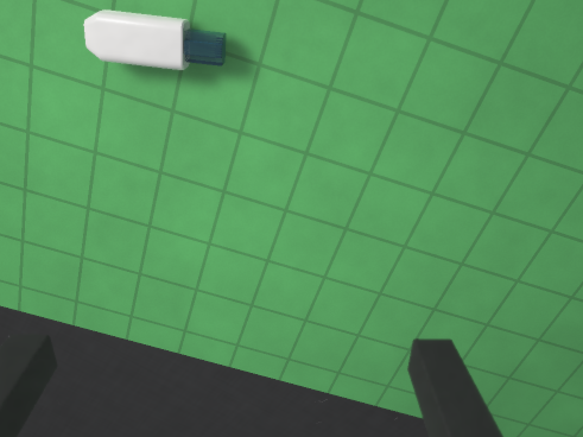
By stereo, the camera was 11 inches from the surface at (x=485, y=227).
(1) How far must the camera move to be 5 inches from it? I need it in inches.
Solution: 6 inches
